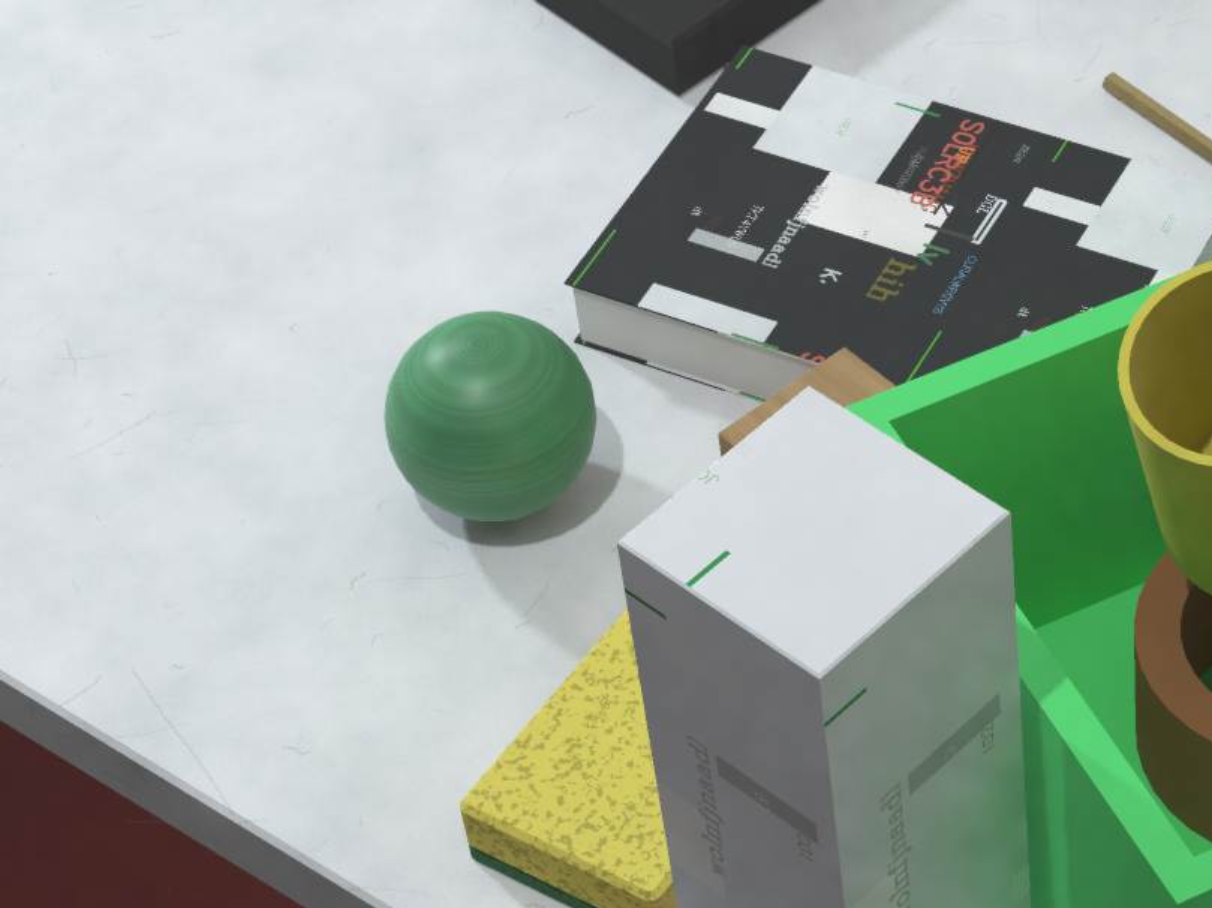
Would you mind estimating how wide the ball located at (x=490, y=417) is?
That'd be about 6.6 cm.
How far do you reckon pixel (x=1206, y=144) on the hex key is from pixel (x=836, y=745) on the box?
Estimated: 43.7 cm.
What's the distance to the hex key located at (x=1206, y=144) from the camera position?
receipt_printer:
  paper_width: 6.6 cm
The hex key located at (x=1206, y=144) sits about 136.4 cm away.
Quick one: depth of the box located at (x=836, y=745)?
That's 98.6 cm.
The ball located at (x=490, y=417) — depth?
Looks like 121.8 cm.
